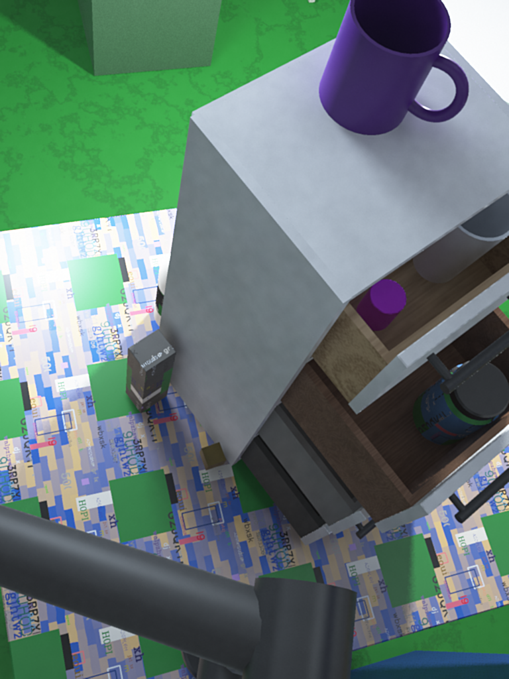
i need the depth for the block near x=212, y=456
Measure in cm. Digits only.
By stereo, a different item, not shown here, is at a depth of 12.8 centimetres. 106.5
